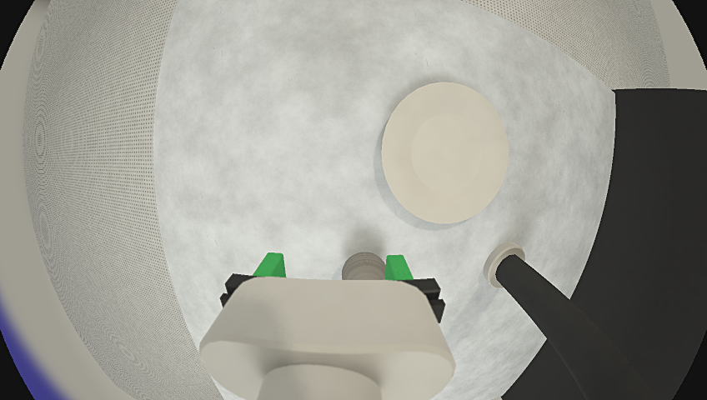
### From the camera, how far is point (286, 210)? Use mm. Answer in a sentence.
The scene depth at point (286, 210) is 327 mm.

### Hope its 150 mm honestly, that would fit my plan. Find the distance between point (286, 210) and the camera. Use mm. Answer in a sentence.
The range from the camera to point (286, 210) is 327 mm.

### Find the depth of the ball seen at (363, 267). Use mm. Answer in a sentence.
The ball seen at (363, 267) has a depth from the camera of 293 mm.

